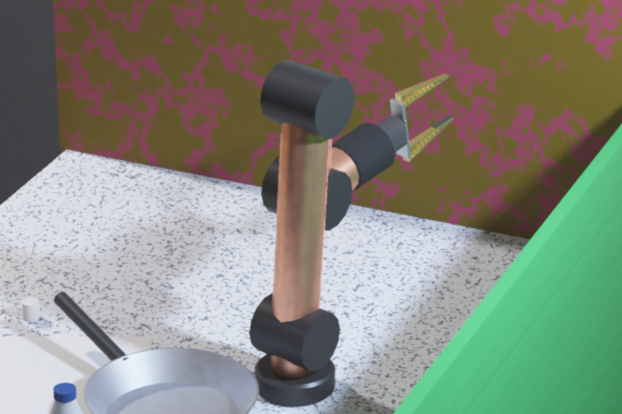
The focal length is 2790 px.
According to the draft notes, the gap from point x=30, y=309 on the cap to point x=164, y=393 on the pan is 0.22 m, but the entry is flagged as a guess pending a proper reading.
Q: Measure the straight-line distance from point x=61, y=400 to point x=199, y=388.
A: 0.32 m
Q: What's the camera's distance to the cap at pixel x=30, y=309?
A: 4.07 m
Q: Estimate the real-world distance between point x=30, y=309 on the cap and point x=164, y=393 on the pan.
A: 0.3 m
